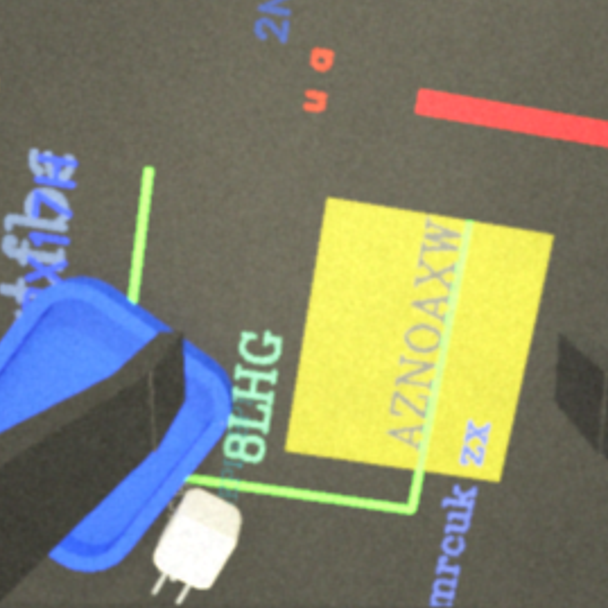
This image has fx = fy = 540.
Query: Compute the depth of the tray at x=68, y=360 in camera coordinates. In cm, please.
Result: 28 centimeters.
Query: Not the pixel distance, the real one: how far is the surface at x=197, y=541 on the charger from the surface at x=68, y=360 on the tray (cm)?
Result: 11 centimeters.
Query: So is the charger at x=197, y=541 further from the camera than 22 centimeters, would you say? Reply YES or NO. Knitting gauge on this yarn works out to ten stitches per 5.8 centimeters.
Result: YES.
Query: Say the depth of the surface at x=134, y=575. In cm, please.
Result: 32 centimeters.
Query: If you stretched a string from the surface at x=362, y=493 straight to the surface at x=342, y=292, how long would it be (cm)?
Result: 11 centimeters.
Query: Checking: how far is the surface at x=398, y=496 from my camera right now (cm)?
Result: 30 centimeters.
